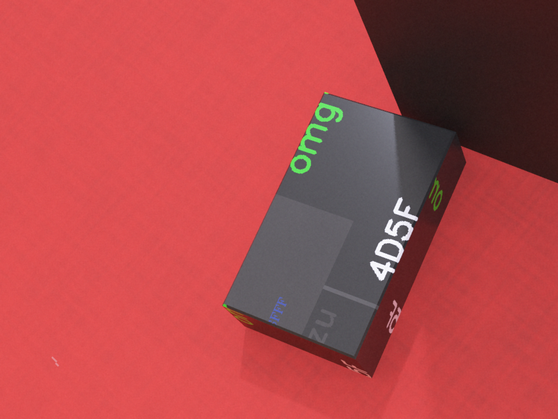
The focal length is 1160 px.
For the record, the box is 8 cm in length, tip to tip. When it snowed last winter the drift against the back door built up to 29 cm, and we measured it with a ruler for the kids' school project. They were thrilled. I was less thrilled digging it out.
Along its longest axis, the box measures 8 cm.
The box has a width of 5.2 cm.
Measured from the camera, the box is 35.5 cm away.
